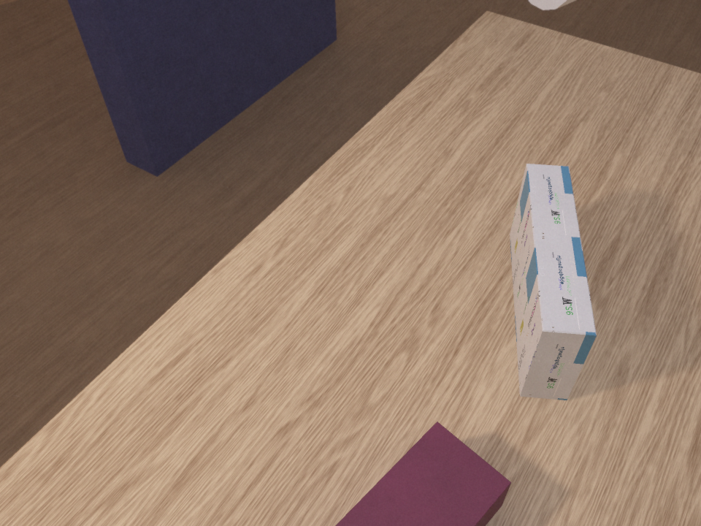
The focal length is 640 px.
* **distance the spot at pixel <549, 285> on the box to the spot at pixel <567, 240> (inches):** 1.9
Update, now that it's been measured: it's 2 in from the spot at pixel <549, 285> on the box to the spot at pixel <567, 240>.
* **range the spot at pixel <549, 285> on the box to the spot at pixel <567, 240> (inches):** 2
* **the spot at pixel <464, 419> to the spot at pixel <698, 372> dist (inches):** 8
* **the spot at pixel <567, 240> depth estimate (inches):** 19.6
